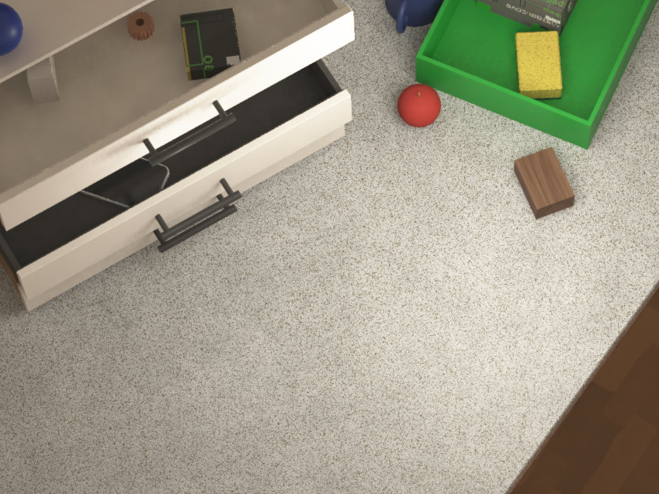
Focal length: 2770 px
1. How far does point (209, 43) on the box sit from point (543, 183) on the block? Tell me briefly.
Roughly 0.56 meters.
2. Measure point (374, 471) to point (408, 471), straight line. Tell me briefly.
0.05 meters or so.
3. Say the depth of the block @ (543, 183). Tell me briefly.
Roughly 3.77 meters.
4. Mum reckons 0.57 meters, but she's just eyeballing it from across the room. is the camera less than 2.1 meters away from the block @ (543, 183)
no
